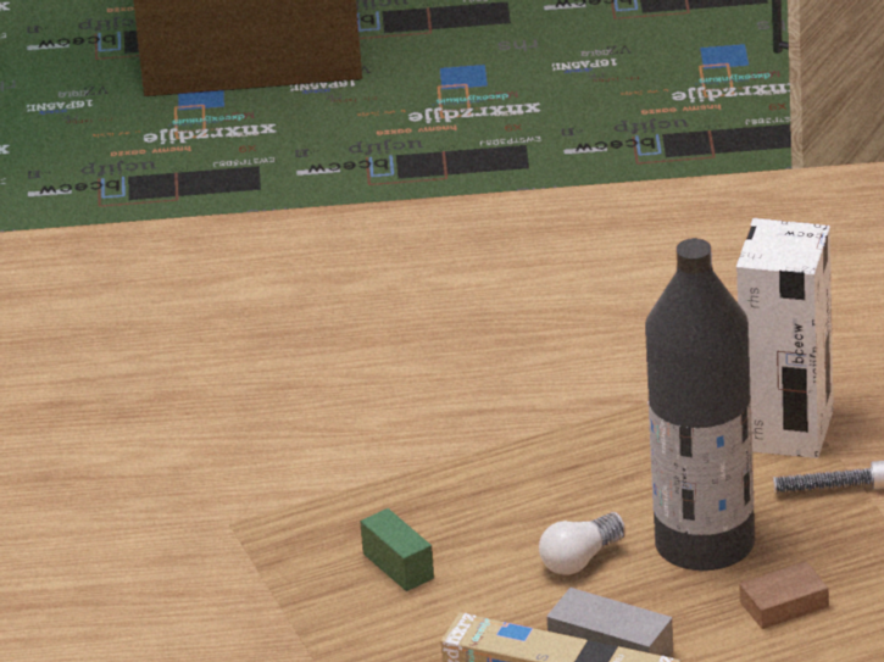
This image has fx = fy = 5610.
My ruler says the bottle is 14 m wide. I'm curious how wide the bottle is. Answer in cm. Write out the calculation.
14 m can't be right, so I'll go by the picture.
Depth ≈ 477.7 cm
Edges: (649, 406), (750, 402)
Apparent span = sqrt((750 - 649)^2 + (406 - 402)^2) = 101 px
Real span = depth * apparent span / focal length = 477.7 * 101 / 5610 = 8.6 cm
